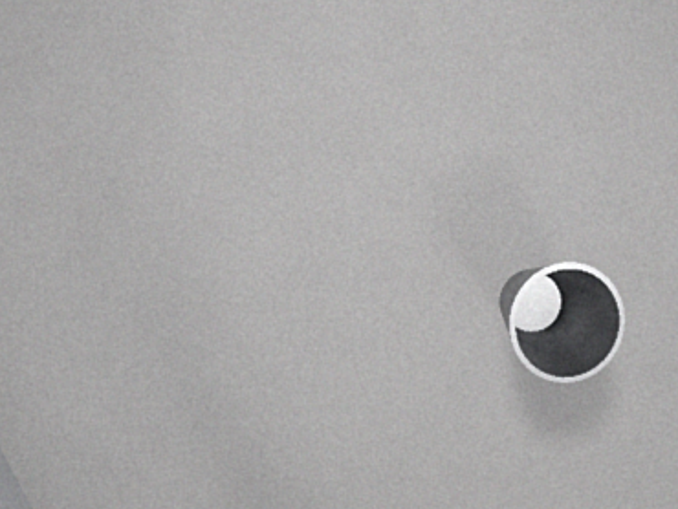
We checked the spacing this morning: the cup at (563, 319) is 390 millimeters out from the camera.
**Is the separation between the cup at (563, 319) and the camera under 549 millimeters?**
Yep.

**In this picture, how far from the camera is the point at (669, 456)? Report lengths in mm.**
Around 400 millimeters.

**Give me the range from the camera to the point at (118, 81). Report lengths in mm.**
Around 441 millimeters.

